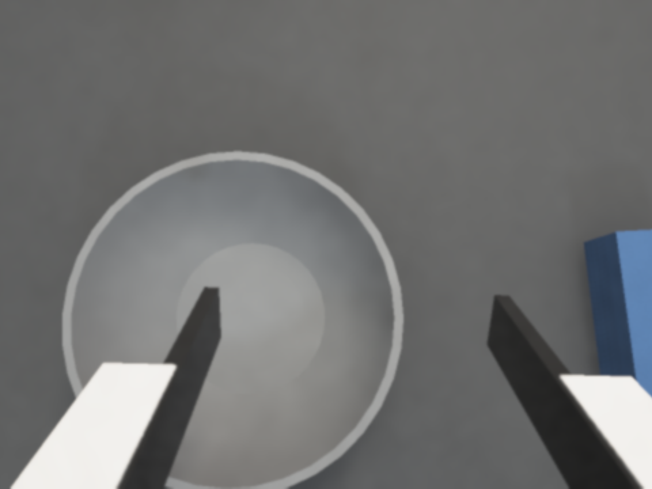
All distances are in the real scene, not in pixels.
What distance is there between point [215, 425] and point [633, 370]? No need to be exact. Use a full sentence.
Measured in 3D, the distance from point [215, 425] to point [633, 370] is 6 inches.

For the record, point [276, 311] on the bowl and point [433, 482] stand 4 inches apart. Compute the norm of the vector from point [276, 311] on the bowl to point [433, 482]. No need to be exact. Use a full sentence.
The segment joining point [276, 311] on the bowl and point [433, 482] has a length of 4 inches.

